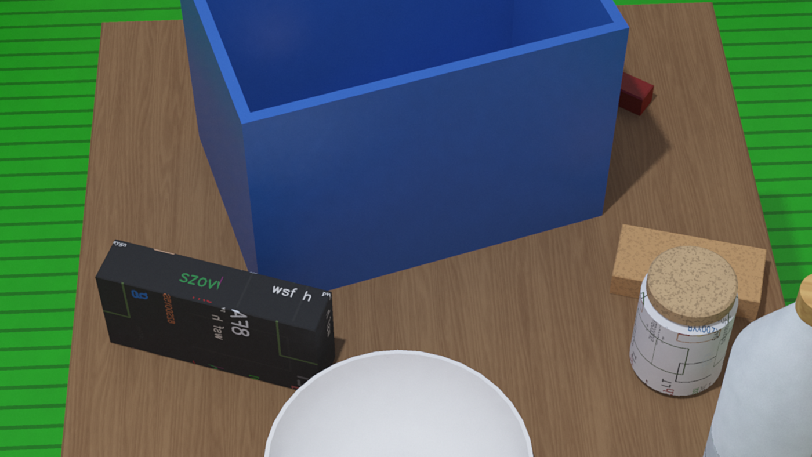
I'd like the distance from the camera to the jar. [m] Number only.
1.22
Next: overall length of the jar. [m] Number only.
0.12
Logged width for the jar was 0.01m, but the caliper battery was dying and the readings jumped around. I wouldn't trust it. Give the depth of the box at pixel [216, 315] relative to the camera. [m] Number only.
1.26
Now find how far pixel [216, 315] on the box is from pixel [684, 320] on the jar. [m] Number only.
0.35
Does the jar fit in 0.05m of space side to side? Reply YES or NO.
NO
